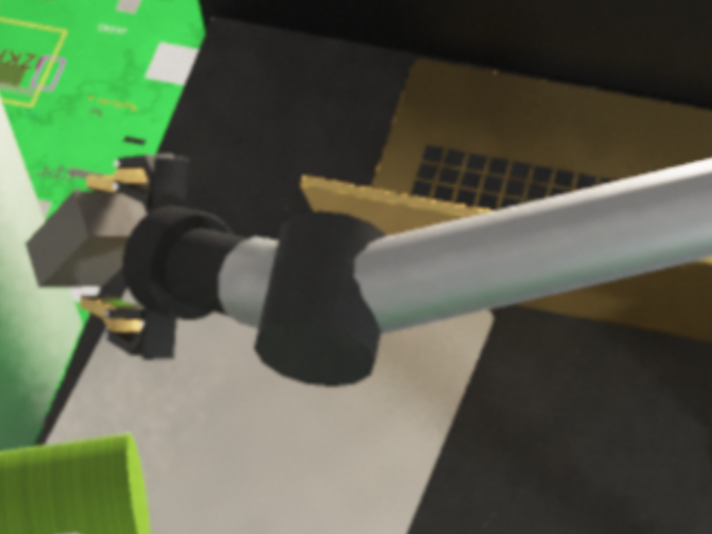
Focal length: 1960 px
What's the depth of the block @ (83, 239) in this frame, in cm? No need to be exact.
approximately 132 cm

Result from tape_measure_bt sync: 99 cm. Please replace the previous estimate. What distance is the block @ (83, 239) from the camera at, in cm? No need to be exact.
99 cm

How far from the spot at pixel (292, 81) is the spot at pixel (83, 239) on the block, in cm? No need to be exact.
approximately 35 cm

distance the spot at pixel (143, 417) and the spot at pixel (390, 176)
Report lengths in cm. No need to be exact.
approximately 22 cm

